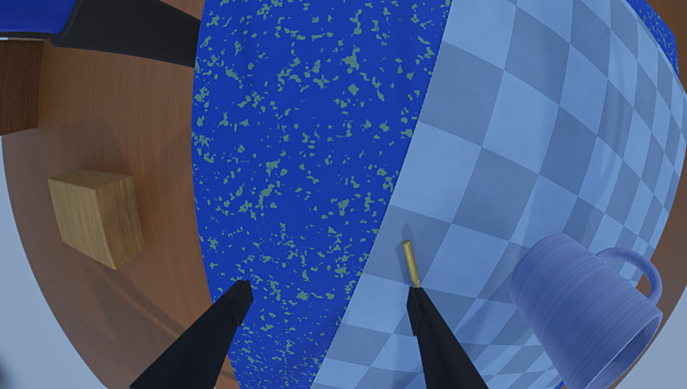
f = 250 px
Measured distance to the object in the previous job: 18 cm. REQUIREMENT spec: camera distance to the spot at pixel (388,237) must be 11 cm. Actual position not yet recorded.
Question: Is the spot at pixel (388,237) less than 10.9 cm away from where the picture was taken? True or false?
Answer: False

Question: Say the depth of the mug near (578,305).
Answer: Roughly 8.9 cm from the viewpoint.

